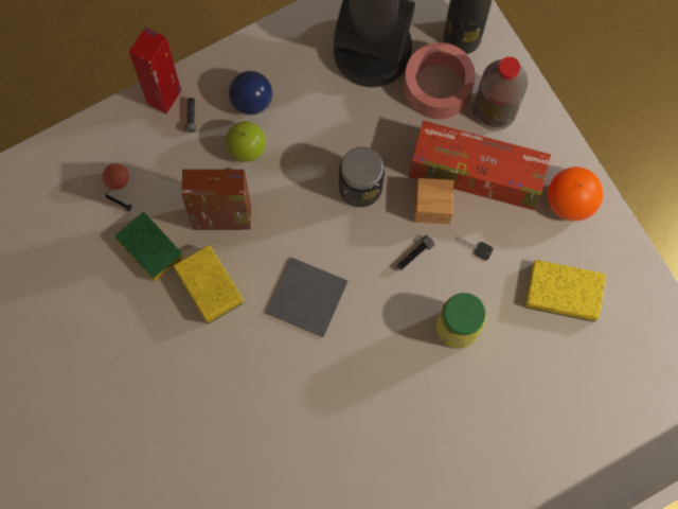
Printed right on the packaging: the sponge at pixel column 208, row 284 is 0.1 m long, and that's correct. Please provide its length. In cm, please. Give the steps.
Actual span ≈ 10.0 cm (your figure)
So the length is 10.0 cm.
